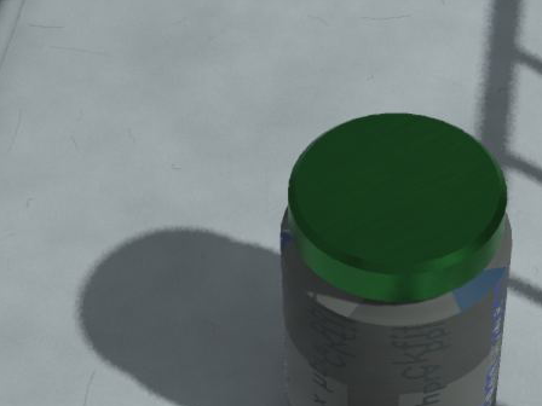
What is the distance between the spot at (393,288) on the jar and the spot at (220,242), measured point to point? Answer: Looks like 14 centimetres.
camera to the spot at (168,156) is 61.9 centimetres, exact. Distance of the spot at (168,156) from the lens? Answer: 61.9 centimetres.
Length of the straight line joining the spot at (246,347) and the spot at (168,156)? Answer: 8.6 centimetres
